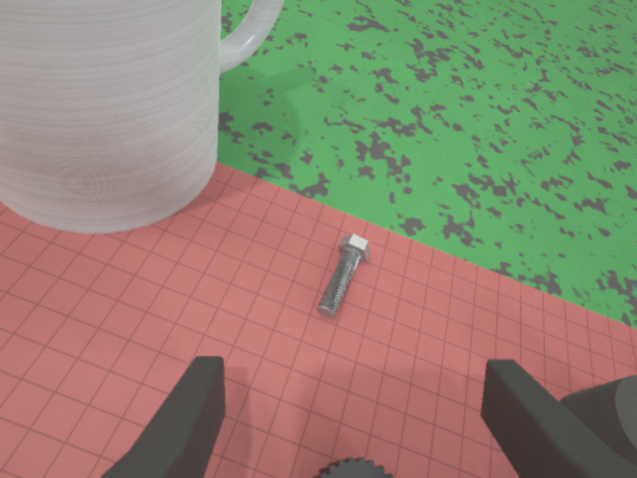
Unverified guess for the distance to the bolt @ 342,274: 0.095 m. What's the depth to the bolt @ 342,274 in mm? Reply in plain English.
127 mm, roughly.
